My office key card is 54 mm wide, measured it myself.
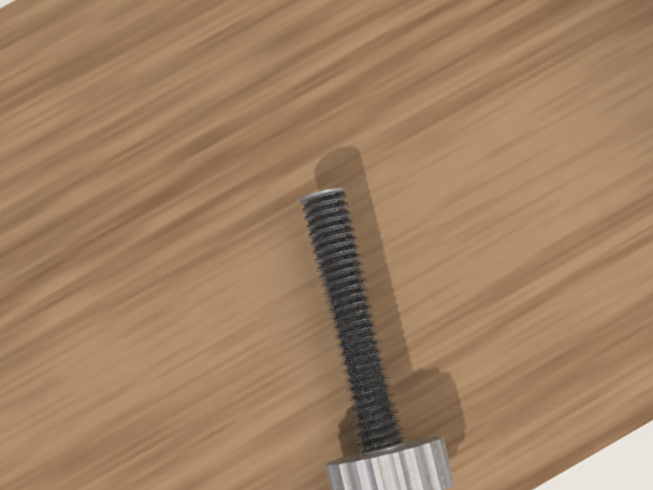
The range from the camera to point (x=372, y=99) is 421 mm.
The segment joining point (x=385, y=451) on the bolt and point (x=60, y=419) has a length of 110 mm.
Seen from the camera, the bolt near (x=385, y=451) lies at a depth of 384 mm.
